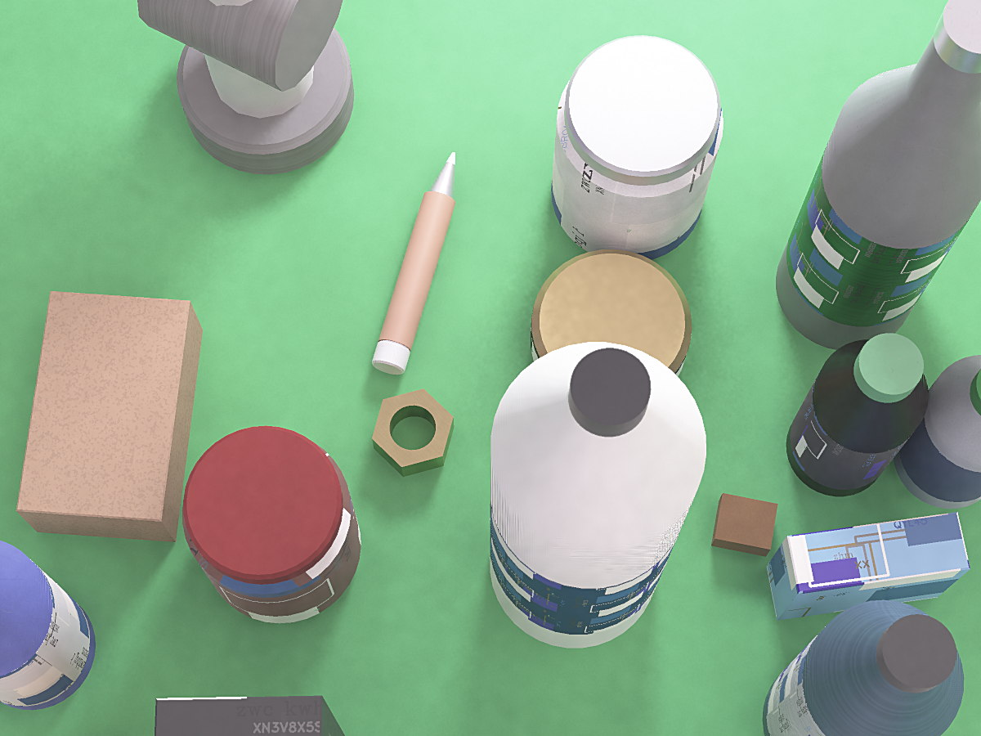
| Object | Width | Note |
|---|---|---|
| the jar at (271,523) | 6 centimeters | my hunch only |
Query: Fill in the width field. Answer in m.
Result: 0.08
